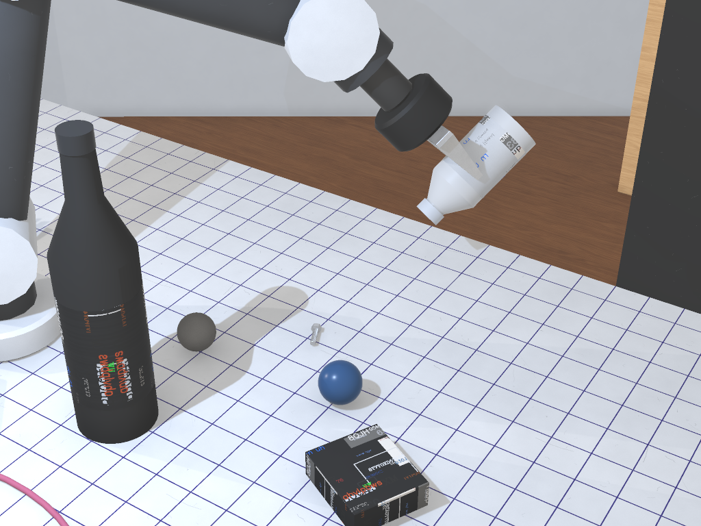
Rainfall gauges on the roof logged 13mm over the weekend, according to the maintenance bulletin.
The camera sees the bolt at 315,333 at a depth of 1098mm.
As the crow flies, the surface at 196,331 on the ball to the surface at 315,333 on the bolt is 124mm.
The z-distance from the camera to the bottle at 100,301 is 883mm.
